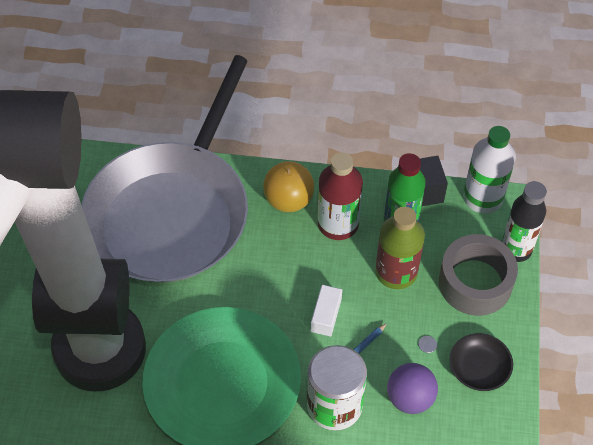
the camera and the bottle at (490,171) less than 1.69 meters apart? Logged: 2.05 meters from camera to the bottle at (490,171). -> no
